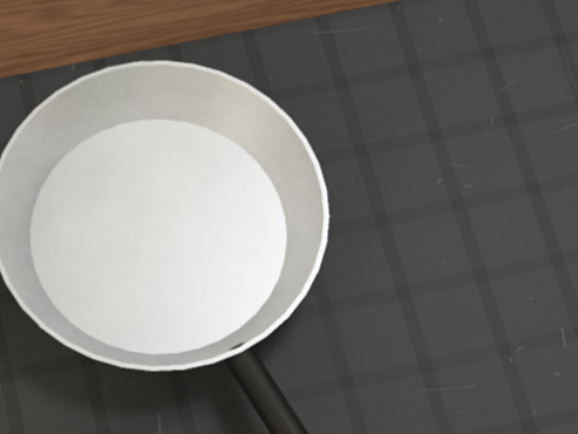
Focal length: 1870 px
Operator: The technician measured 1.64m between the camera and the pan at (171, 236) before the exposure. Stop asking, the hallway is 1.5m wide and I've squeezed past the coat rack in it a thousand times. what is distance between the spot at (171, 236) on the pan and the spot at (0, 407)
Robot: 0.21m
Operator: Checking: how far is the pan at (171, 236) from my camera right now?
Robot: 1.64m
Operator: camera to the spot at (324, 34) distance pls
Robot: 1.74m
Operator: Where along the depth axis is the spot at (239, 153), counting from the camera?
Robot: 1.68m
